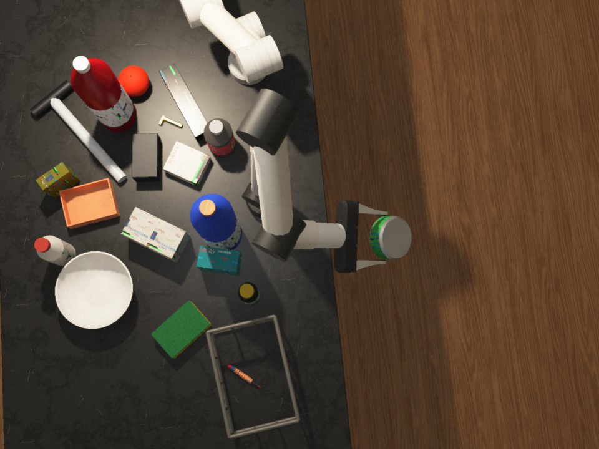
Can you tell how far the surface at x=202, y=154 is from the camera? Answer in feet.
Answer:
About 5.6 ft.
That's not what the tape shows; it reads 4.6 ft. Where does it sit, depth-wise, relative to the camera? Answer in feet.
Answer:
4.6 ft.
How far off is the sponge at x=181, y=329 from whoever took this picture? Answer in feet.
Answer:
About 4.4 ft.
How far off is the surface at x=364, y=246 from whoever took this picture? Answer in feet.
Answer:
About 6.8 ft.
